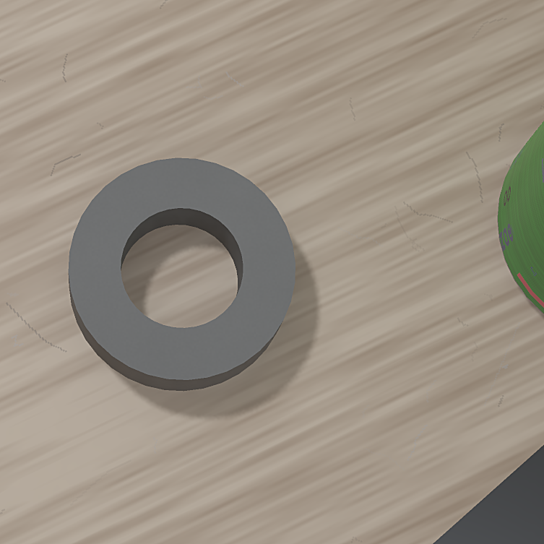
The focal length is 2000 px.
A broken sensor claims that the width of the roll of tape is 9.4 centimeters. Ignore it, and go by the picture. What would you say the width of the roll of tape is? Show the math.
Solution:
Distance from the camera ≈ 52.2 cm
Edge pixels: (68, 274), (295, 274)
Size in the image = 295 - 68 = 227 px
True size = distance from the camera × size in the image / focal length = 52.2 × 227 / 2000 = 5.9 cm
